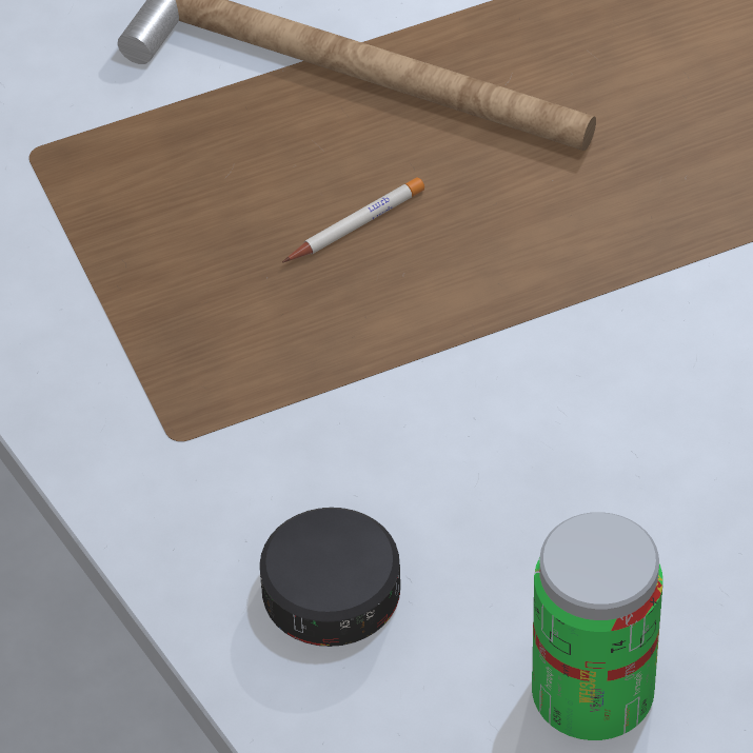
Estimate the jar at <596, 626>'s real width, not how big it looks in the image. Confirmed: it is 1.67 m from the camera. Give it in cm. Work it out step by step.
Distance from the camera = 167.0 cm (from the question)
Endpoints: (533, 624), (658, 627)
Size in the image = √((658 − 533)² + (627 − 624)²) = 125 px
Focal length ≈ 3080 px
Actual size = distance from the camera × size in the image / focal length = 167.0 × 125 / 3080 = 6.8 cm
